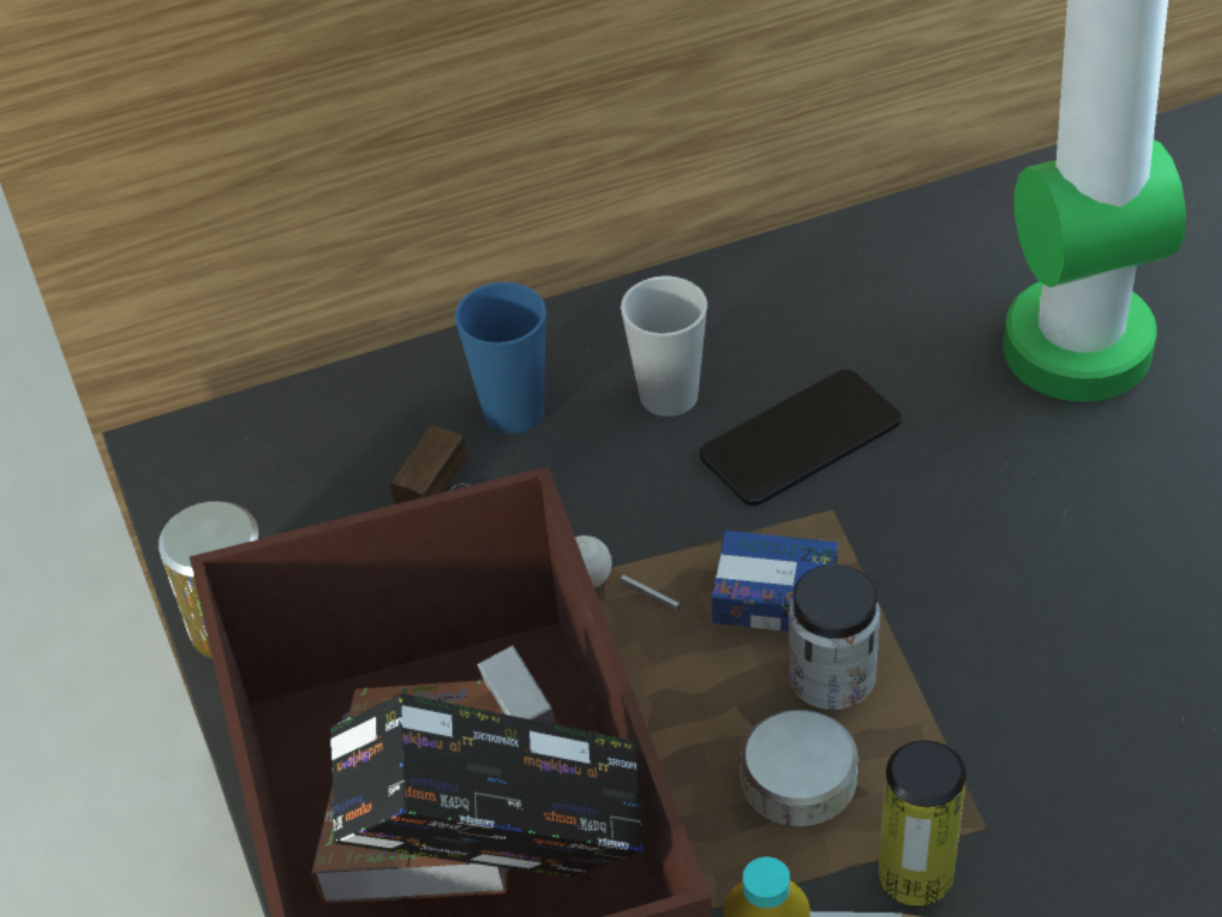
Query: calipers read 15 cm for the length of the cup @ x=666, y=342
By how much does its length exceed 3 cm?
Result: 12 cm
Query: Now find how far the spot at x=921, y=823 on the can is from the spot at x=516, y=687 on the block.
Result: 38 cm
